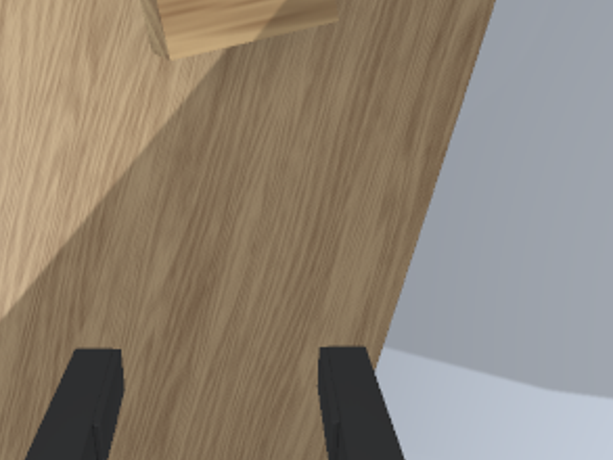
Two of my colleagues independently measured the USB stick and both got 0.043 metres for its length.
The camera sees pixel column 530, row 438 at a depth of 0.523 metres.
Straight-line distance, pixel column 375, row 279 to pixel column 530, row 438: 0.227 metres.
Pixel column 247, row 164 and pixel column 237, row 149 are 0.01 metres apart.
